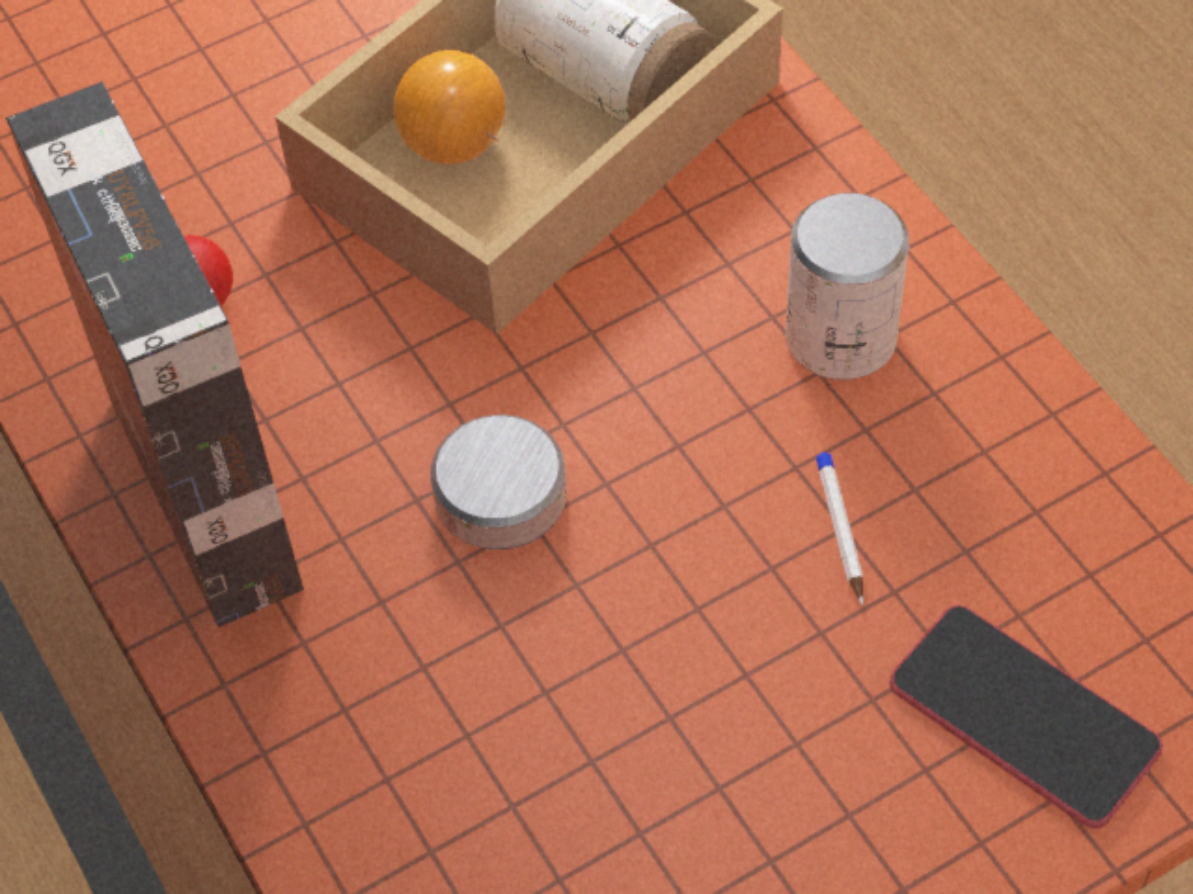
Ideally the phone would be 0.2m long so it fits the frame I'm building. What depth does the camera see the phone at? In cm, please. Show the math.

Real span ≈ 15.3 cm
Edges: (920, 641), (1134, 789)
Apparent span = sqrt((1134 - 920)^2 + (789 - 641)^2) = 260 px
Focal length ≈ 2270 px
Depth = focal length * real span / apparent span = 2270 * 15.3 / 260 = 133.6 cm
